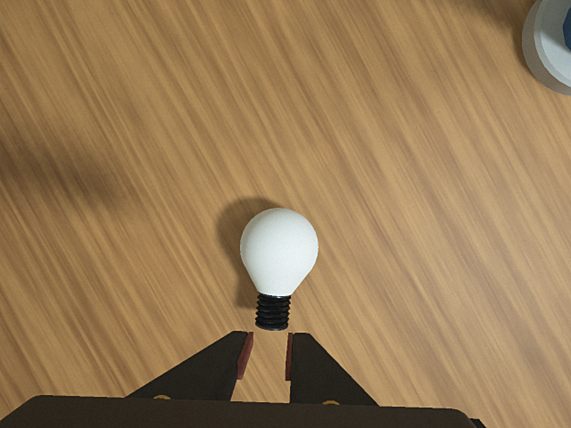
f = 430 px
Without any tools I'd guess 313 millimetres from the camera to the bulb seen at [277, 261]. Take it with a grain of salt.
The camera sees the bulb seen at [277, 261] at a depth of 288 millimetres.
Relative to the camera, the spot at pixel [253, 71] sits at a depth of 339 millimetres.
